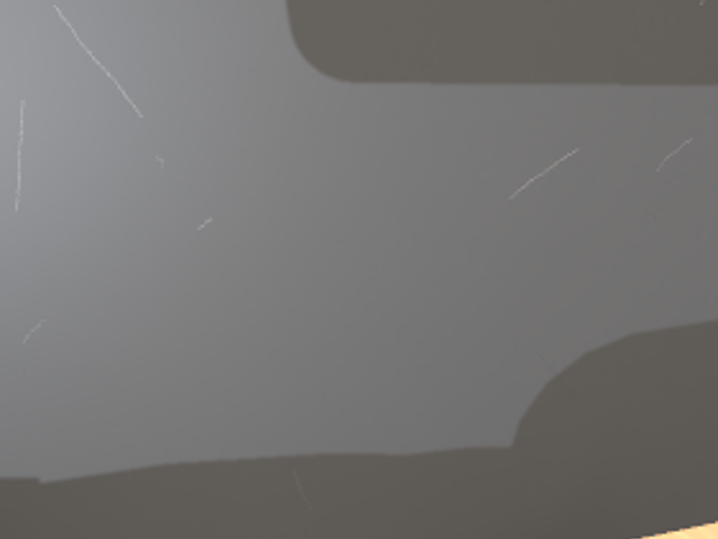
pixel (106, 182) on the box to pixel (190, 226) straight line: 0.9 centimeters
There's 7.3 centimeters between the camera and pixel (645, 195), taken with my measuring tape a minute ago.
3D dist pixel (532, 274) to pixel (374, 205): 1.6 centimeters
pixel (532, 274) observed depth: 7.4 centimeters
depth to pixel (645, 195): 7.3 centimeters
